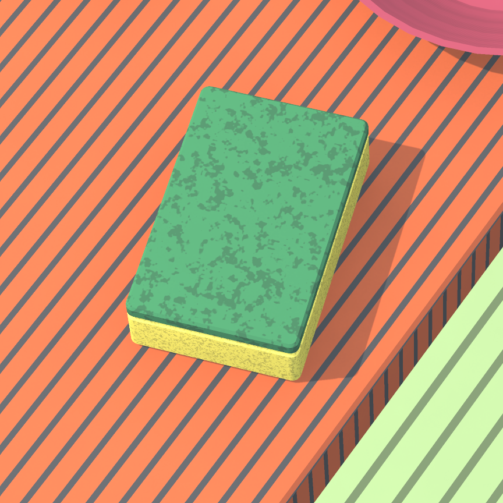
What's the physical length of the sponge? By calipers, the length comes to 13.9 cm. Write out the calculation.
Real size ≈ 13.9 cm (your figure)
So the length is 13.9 cm.
